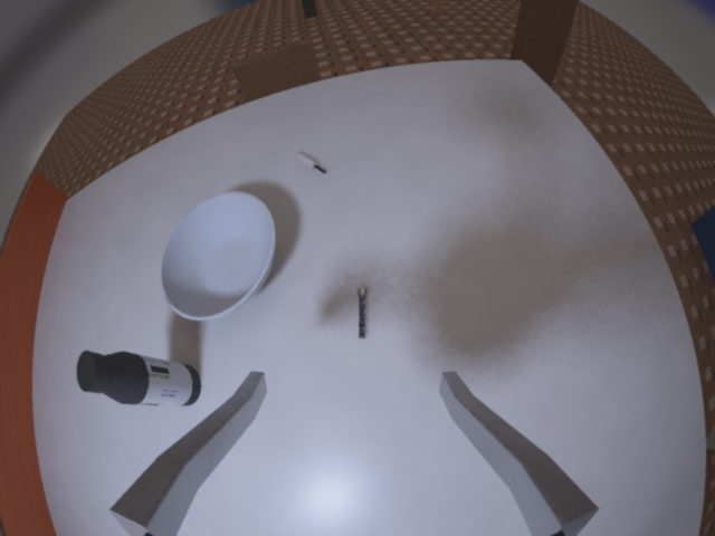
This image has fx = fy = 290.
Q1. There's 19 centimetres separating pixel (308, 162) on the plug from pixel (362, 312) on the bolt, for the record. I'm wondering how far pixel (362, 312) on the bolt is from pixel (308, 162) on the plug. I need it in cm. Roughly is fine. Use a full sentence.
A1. As the crow flies, pixel (308, 162) on the plug to pixel (362, 312) on the bolt is 19 centimetres.

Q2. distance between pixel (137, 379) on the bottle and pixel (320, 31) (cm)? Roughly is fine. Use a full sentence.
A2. A straight line from pixel (137, 379) on the bottle to pixel (320, 31) would be 258 centimetres long.

